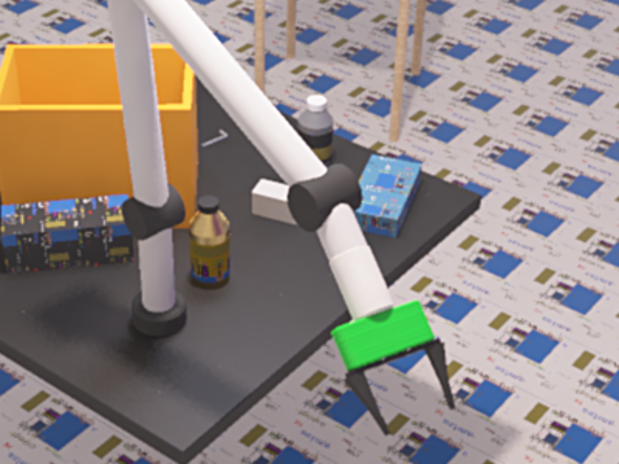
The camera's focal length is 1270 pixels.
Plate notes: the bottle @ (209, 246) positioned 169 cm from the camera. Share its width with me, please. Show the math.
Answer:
Depth ≈ 169.0 cm (as stated)
Endpoints: (189, 243), (227, 241)
Span in the image = √((227 − 189)² + (243 − 241)²) = 38 px
Physical span = depth × span in the image / focal length = 169.0 × 38 / 1270 = 5.1 cm
